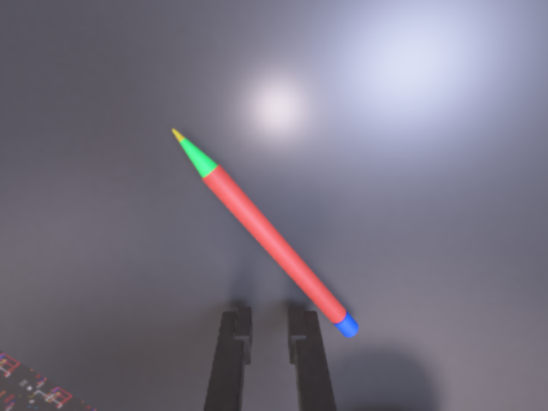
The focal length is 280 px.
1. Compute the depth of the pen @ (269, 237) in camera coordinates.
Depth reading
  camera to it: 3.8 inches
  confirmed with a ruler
3.8 inches
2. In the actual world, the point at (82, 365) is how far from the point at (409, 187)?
Around 6.3 inches
